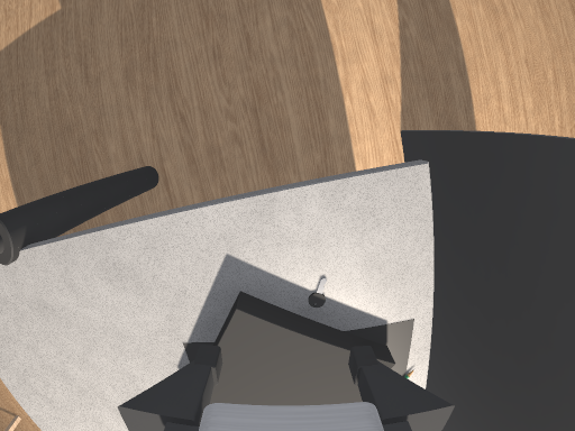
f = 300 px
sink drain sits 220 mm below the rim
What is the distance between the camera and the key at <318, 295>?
That's 395 mm.
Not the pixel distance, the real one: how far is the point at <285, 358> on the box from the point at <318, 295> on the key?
It's about 98 mm.
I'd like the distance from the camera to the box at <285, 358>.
Roughly 373 mm.
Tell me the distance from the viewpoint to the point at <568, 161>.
About 319 mm.
